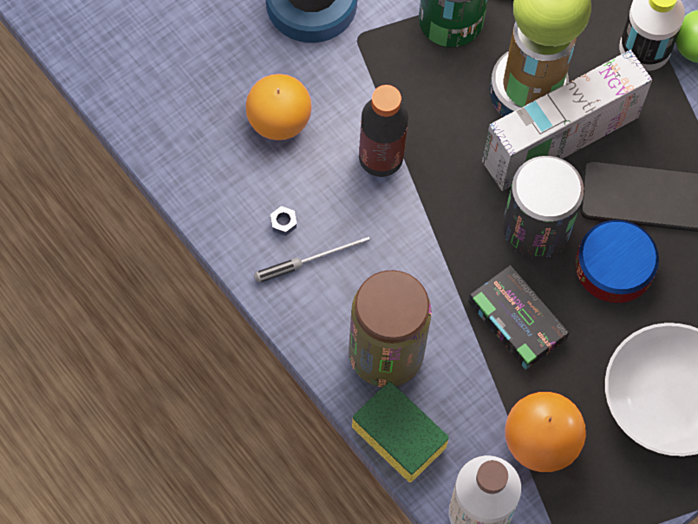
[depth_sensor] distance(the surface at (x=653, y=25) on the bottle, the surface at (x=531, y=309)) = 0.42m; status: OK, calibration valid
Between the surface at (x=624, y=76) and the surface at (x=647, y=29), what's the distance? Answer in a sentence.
I get 0.08m.

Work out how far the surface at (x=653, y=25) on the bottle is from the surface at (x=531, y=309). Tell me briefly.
Straight line: 0.42m.

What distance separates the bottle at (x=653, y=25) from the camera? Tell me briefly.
2.57m.

